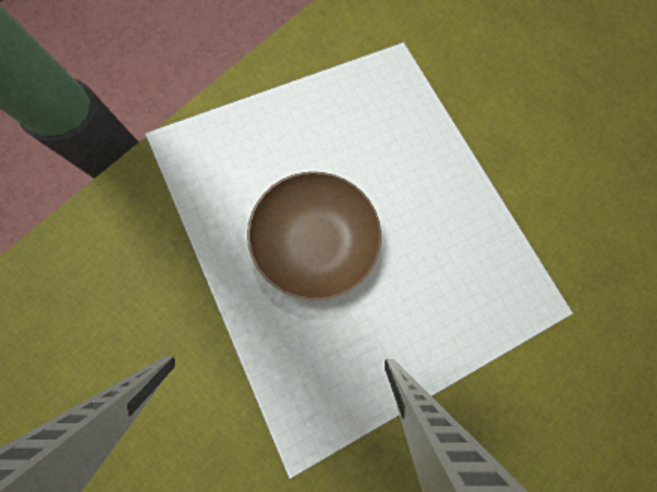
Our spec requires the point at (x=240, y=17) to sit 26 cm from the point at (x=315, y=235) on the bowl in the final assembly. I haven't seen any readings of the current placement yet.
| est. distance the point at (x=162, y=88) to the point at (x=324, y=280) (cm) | 119.9 |
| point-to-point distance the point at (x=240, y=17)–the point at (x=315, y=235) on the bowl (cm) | 133.4 |
